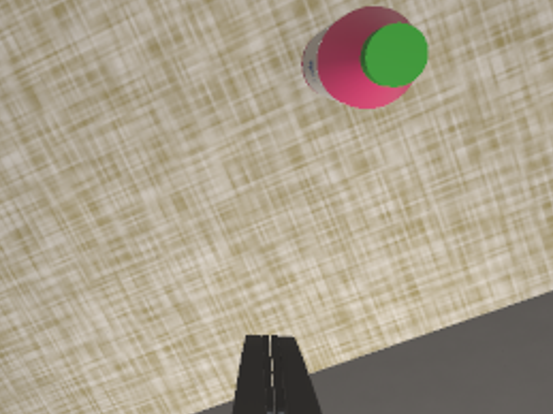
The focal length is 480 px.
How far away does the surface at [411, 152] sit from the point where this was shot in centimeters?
44.7 cm
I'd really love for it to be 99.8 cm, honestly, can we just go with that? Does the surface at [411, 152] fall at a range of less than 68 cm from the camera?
Yes
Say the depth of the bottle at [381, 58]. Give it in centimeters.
24 cm
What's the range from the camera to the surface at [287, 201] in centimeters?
45.4 cm
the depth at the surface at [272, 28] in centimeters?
41.2 cm
